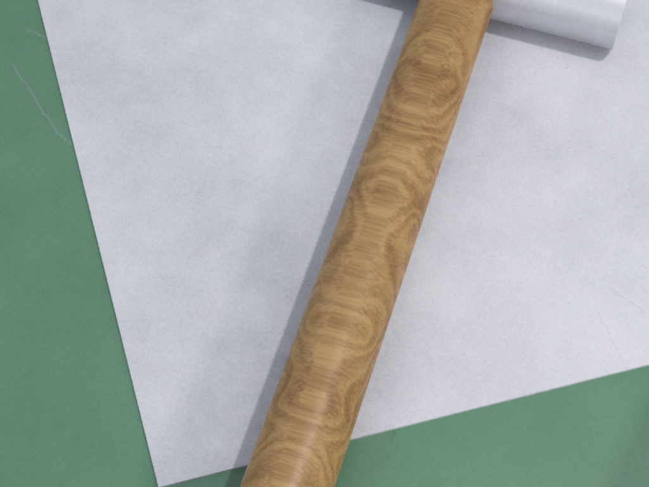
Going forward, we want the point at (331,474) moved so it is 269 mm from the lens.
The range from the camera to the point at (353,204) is 467 mm.
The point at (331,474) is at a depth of 423 mm.
